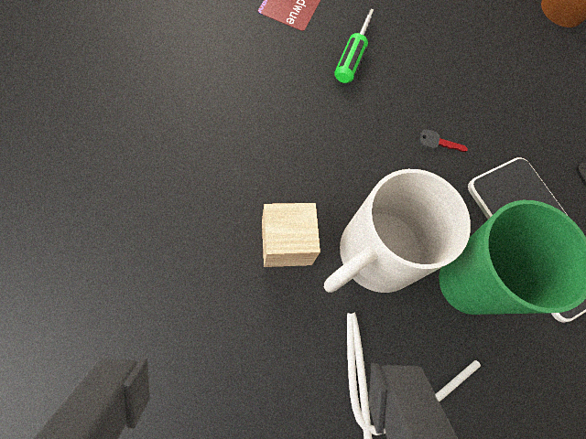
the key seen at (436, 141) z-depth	16.5 in
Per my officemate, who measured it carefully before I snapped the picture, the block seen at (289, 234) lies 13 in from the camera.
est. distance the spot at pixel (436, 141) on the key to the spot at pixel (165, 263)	11 in
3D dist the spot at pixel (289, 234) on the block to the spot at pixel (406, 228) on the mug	4.6 in
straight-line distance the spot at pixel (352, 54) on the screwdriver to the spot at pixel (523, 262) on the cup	9.8 in
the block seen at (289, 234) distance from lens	13 in
